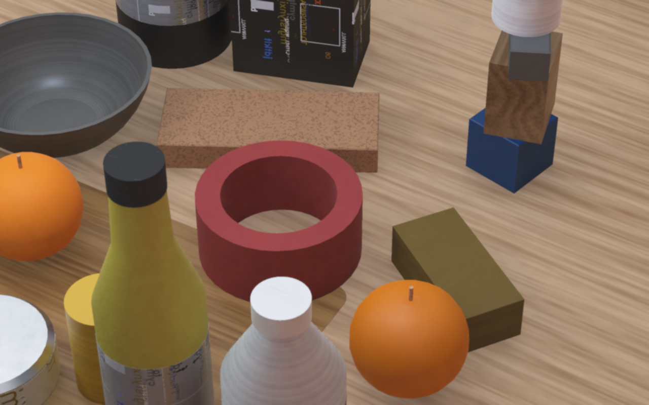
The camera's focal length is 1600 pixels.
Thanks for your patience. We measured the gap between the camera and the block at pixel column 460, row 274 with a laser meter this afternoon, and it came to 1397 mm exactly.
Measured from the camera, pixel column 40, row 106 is 1638 mm away.
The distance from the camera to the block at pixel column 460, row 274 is 1397 mm.
